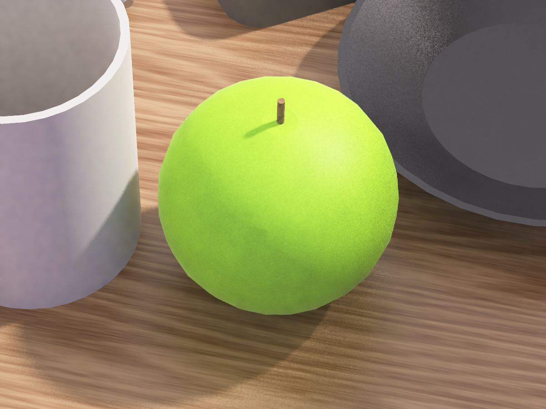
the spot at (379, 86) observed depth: 677 mm
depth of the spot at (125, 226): 623 mm
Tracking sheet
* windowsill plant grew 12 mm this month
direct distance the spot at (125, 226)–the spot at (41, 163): 64 mm
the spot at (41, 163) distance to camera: 566 mm
